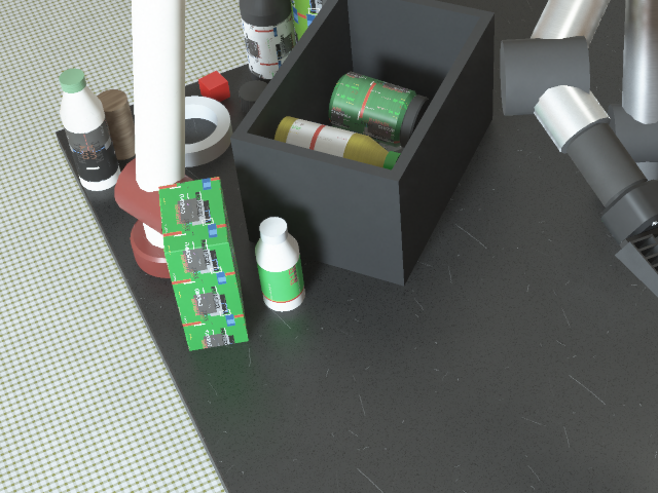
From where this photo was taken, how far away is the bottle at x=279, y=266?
143 centimetres
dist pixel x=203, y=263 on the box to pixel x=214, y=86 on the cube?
43 centimetres
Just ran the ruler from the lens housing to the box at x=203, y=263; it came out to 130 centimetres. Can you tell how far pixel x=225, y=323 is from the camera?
137 centimetres
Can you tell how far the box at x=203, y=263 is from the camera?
130 centimetres
